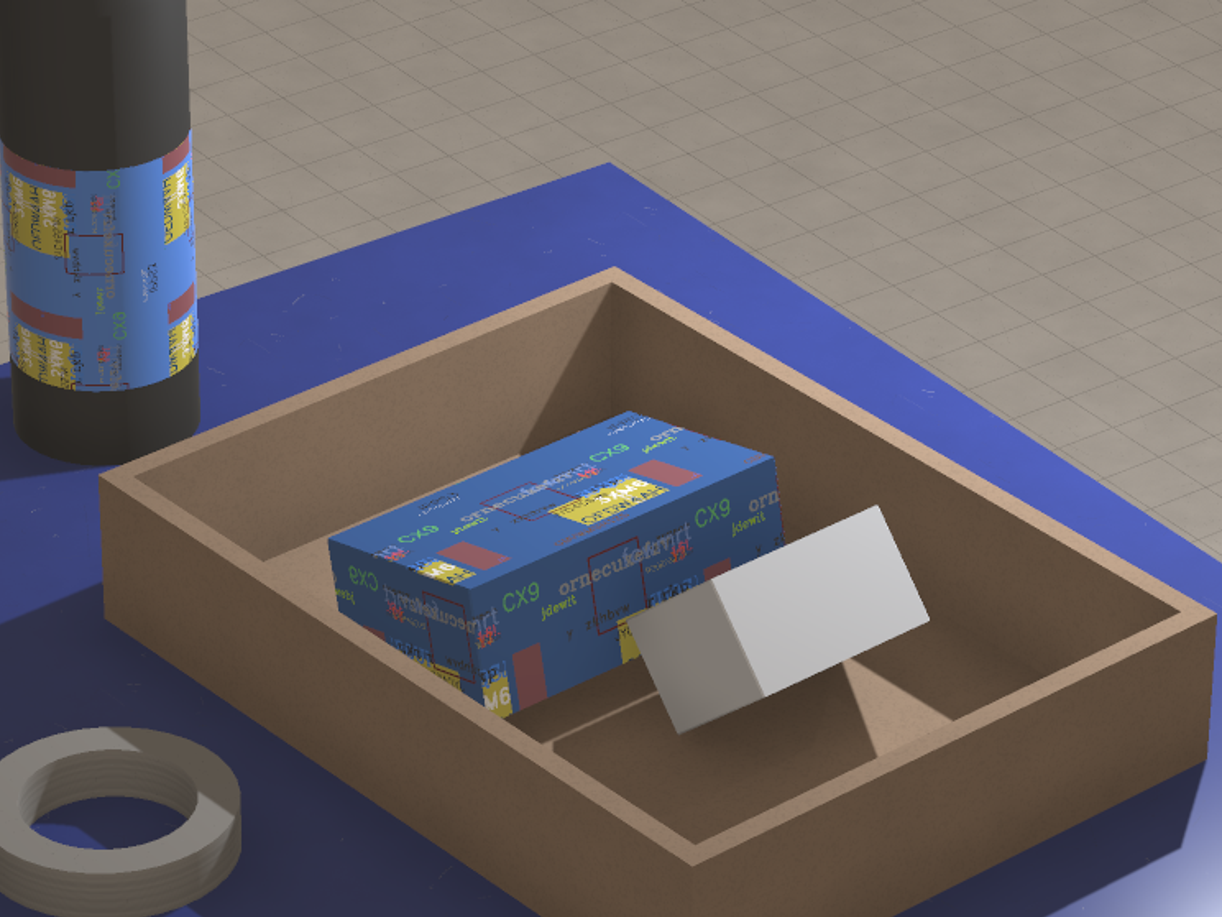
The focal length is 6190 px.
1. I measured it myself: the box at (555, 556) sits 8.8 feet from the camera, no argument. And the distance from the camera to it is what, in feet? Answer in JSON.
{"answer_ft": 8.8}
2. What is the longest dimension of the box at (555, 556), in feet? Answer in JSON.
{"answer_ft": 0.6}
